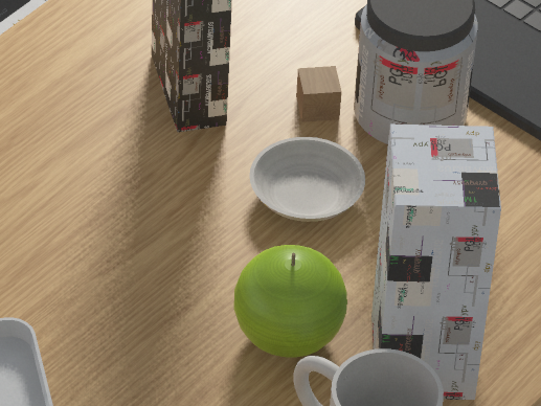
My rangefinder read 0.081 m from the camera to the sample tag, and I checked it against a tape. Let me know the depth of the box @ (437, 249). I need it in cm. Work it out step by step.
True size ~ 16.3 cm
Opposite edges: (426, 362), (449, 126)
Size in pixels = sqrt((449 - 426)**2 + (362 - 126)**2) = 237 px
Focal length ~ 2870 px
Distance from the camera = focal length * true size / size in pixels = 2870 * 16.3 / 237 = 197.4 cm
